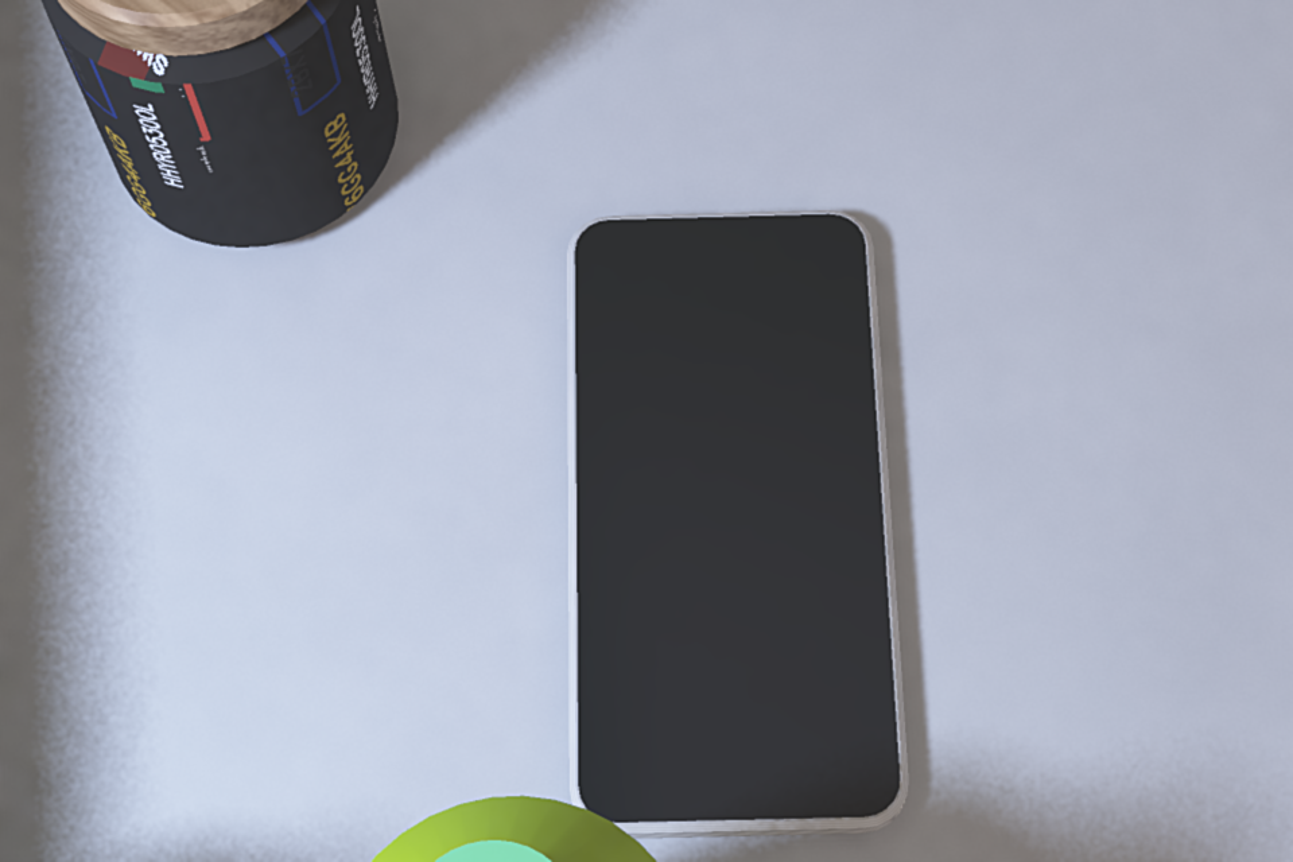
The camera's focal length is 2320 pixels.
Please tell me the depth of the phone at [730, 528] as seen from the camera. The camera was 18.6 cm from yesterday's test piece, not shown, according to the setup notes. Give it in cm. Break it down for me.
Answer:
Physical span ≈ 7.6 cm
Opposite edges: (569, 528), (891, 520)
Span in pixels = √((891 - 569)² + (528 - 520)²) = 322 px
Distance = focal length × physical span / span in pixels = 2320 × 7.6 / 322 = 54.8 cm
